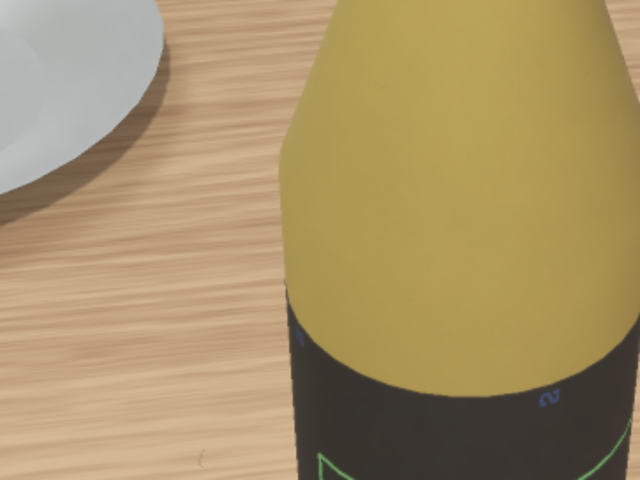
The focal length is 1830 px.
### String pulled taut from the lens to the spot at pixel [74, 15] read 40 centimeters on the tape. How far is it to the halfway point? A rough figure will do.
20 centimeters

